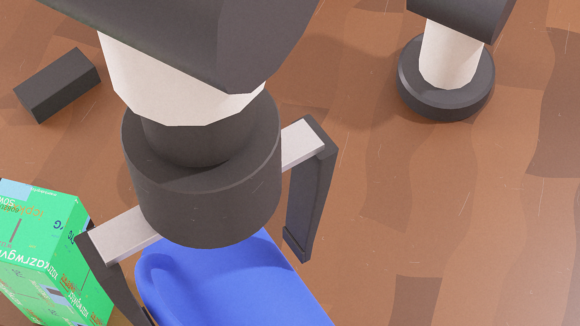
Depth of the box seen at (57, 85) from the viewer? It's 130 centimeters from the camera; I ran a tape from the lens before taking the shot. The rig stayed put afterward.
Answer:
130 centimeters
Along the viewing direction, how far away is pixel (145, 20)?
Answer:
34.1 centimeters
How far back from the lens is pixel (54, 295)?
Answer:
98.9 centimeters
